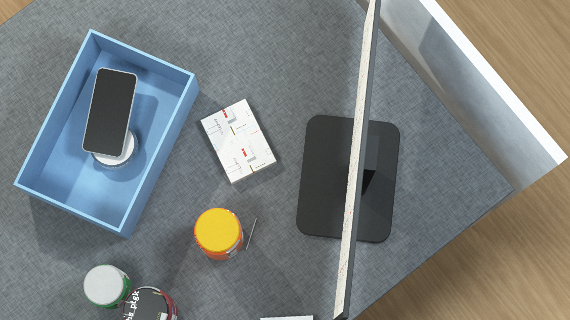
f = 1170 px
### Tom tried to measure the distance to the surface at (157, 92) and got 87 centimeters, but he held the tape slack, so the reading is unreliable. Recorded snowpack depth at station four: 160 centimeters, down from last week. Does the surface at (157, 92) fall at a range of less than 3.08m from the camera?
Yep

